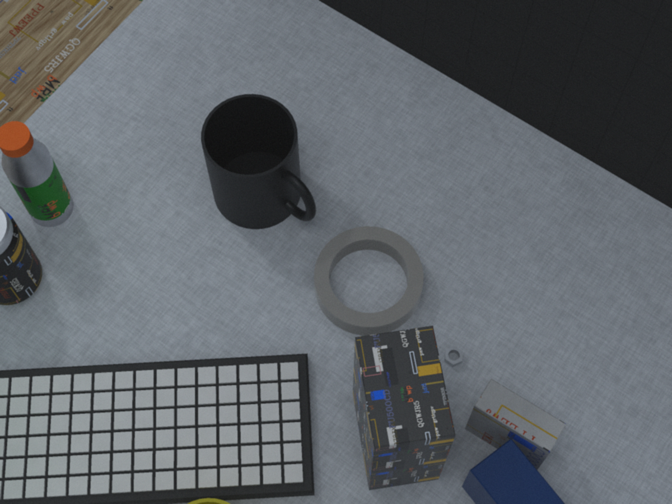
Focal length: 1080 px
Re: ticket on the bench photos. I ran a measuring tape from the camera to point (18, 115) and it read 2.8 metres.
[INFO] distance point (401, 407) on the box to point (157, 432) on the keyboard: 0.32 metres
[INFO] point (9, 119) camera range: 2.794 metres
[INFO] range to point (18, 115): 2.8 metres
